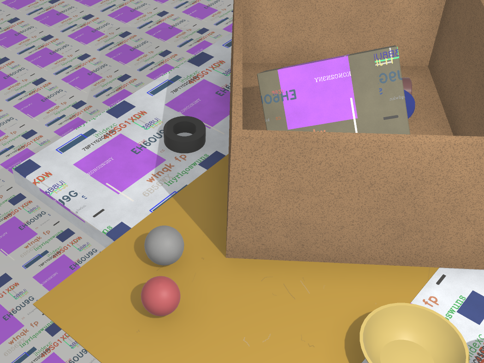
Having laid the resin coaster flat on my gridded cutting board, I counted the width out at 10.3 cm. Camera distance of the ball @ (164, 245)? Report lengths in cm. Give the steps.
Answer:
Physical size ≈ 4.1 cm
Edges: (144, 245), (183, 245)
Size in the image = 183 − 144 = 39 px
Focal length ≈ 670 px
Depth = focal length × physical size / size in the image = 670 × 4.1 / 39 = 70.4 cm
